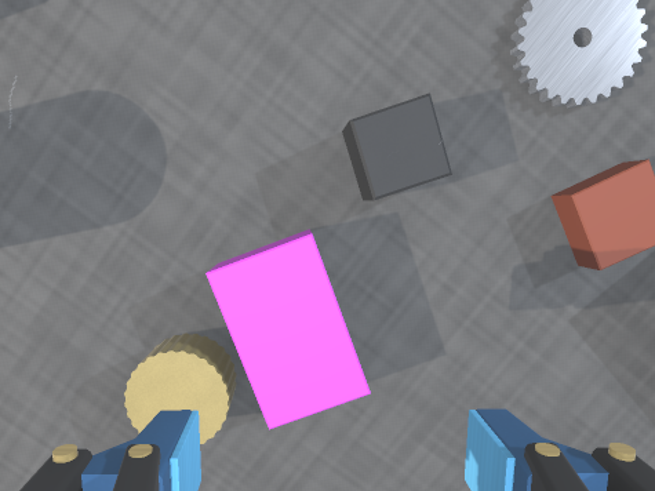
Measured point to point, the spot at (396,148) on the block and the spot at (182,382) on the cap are 0.13 meters apart.
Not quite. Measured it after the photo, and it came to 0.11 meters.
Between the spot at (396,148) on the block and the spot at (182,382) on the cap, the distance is 0.11 meters.
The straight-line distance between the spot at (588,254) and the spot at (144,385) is 0.17 meters.
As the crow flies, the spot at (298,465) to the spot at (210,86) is 0.16 meters.
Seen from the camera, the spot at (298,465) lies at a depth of 0.2 meters.
